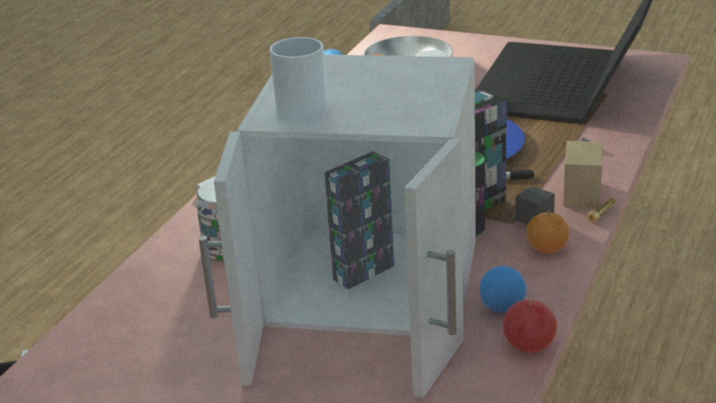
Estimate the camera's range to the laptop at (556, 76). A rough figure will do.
2.3 meters
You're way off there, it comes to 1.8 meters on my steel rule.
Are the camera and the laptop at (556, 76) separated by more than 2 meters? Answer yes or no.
No
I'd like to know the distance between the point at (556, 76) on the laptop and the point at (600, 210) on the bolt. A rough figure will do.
0.4 meters
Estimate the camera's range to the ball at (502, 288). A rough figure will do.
1.2 meters
